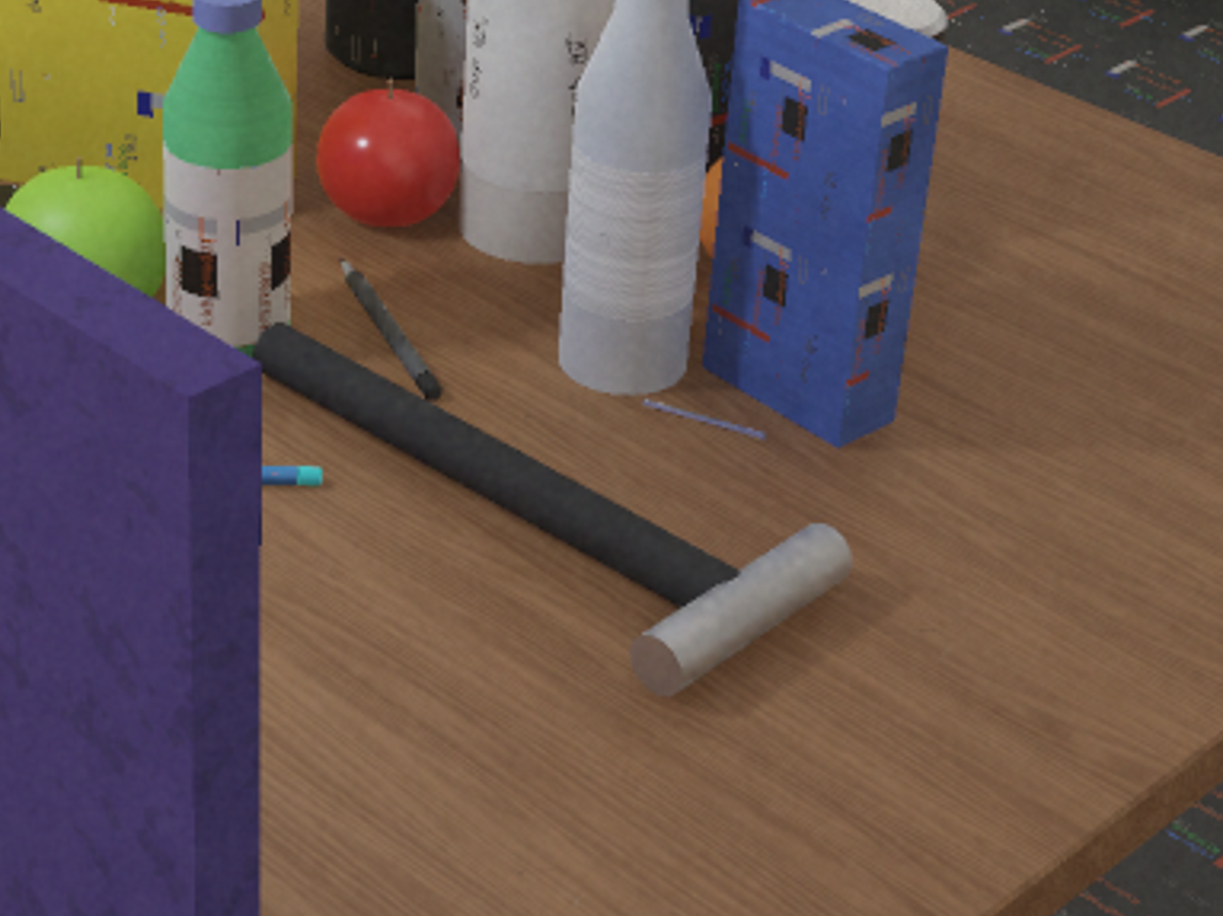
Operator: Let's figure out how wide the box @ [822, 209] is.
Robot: 0.09 m
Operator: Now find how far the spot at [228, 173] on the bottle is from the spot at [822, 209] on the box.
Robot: 0.26 m
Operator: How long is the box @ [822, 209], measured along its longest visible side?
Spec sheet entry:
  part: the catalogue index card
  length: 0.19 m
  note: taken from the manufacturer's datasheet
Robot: 0.19 m
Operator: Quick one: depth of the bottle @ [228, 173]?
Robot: 1.25 m
